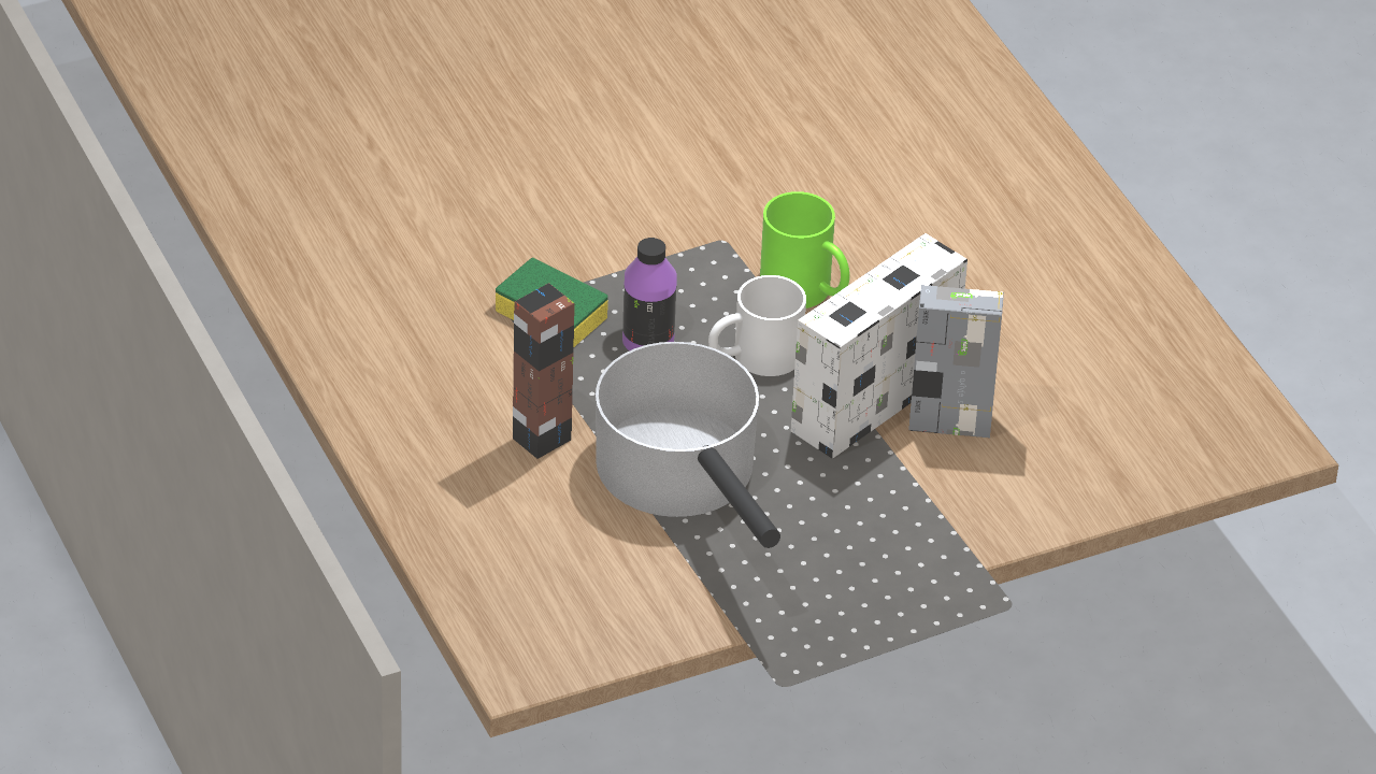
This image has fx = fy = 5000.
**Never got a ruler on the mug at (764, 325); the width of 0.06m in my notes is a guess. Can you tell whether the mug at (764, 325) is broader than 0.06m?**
yes

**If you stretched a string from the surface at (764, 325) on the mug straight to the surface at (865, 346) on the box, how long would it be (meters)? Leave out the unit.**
0.15

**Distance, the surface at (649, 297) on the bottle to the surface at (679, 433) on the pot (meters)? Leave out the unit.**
0.15

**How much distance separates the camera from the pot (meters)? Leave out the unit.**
5.28

